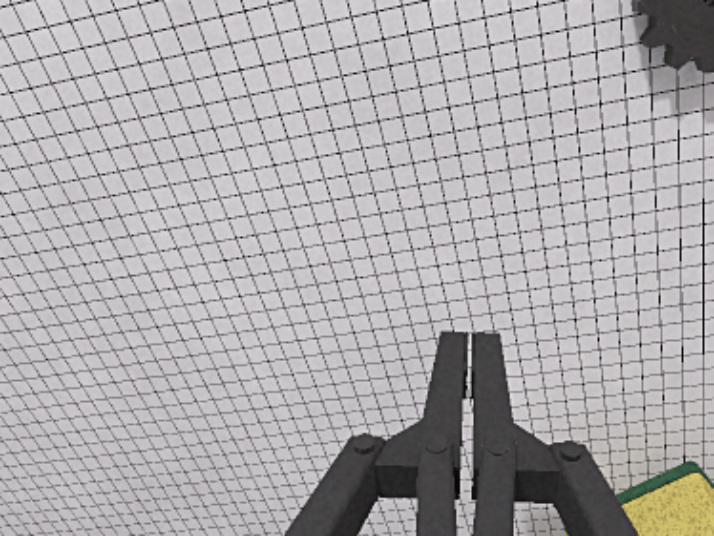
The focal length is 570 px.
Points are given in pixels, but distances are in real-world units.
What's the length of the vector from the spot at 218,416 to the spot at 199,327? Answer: 1.9 in
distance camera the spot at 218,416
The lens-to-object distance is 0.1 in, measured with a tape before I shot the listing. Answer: Roughly 10.6 in. The 0.1 in figure must have the wrong number or unit.
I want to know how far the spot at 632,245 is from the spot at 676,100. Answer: 2 in
